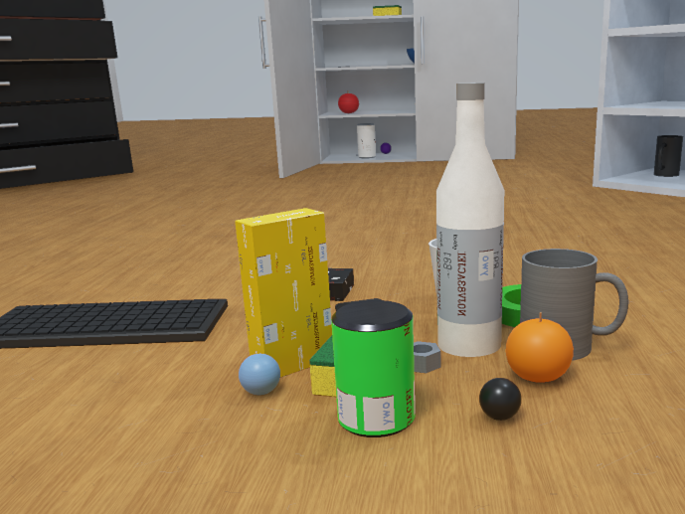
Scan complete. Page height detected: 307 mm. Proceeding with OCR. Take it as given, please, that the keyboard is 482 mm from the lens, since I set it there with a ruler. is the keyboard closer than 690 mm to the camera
yes
